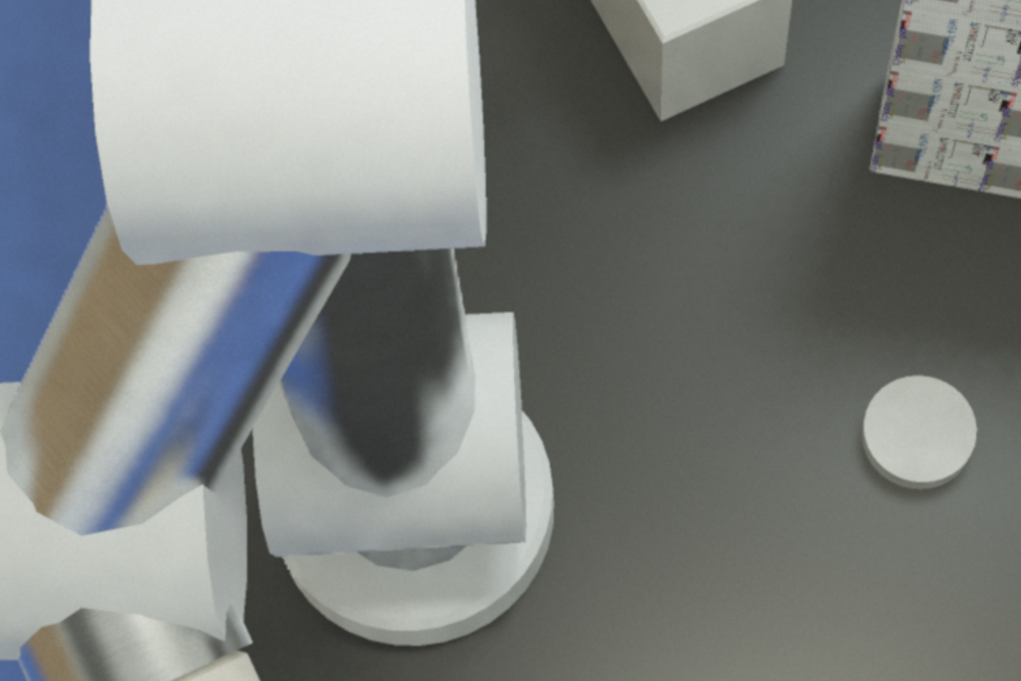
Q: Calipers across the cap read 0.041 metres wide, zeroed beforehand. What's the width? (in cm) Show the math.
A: Physical size ≈ 4.1 cm (given)
So the width is 4.1 cm.
